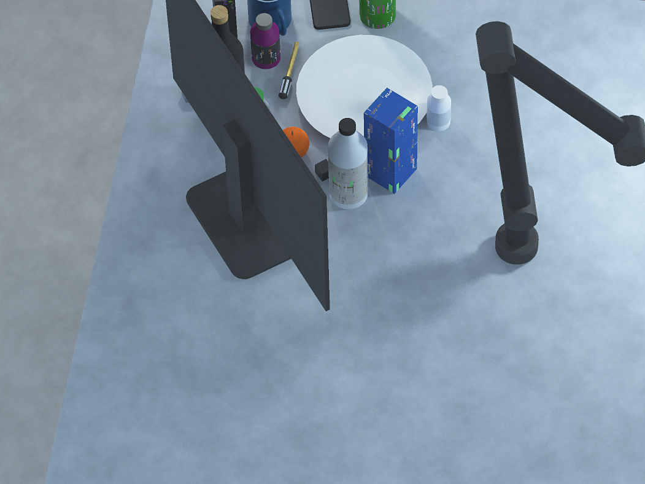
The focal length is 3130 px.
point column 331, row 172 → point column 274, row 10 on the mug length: 1.3 feet
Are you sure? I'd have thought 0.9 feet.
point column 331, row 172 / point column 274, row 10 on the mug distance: 1.3 feet
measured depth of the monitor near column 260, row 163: 17.6 feet
